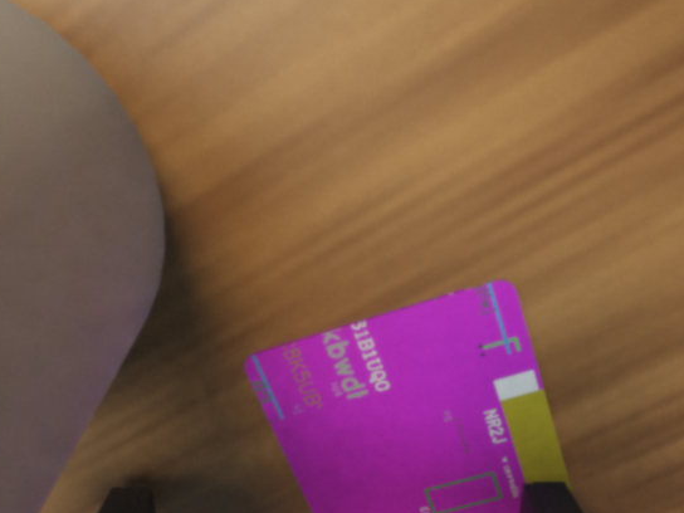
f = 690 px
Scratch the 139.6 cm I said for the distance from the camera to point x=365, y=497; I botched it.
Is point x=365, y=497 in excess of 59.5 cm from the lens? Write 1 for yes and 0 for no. 0
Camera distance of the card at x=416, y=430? About 14.1 cm.
